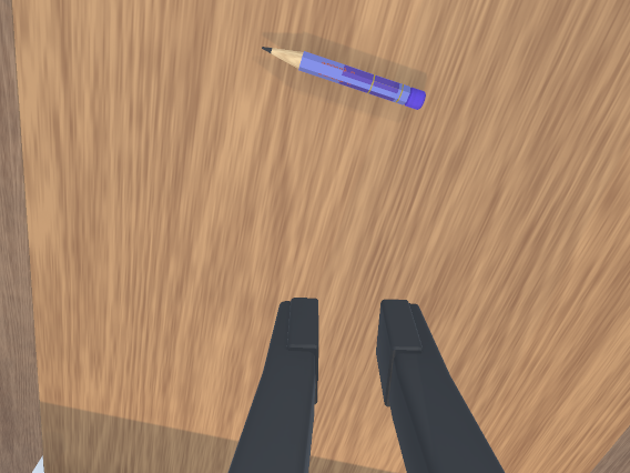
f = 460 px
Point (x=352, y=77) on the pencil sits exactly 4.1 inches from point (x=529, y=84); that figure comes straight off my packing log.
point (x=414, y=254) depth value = 12.9 inches
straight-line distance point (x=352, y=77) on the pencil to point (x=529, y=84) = 4.1 inches
